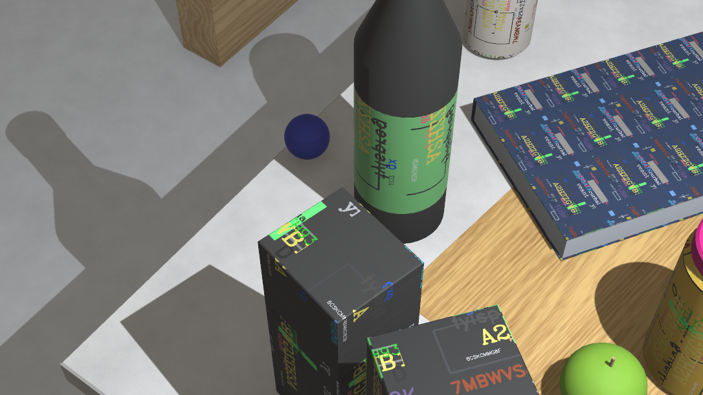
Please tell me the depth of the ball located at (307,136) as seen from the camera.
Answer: Roughly 868 mm
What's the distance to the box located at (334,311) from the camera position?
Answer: Roughly 578 mm
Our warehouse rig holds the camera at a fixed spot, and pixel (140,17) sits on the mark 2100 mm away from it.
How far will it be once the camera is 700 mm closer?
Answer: 1400 mm
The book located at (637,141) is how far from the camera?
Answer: Roughly 886 mm
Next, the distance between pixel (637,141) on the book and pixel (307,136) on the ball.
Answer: Roughly 284 mm
